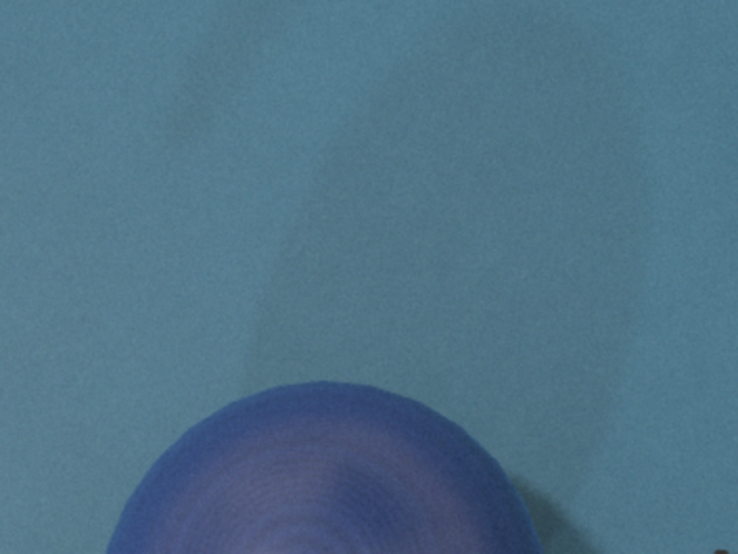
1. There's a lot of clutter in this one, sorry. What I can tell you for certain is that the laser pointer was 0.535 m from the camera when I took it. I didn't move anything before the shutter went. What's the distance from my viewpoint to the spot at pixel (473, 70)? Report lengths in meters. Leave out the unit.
0.157
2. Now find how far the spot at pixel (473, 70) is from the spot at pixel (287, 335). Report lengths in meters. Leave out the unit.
0.04
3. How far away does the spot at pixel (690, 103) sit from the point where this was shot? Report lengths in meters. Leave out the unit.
0.154
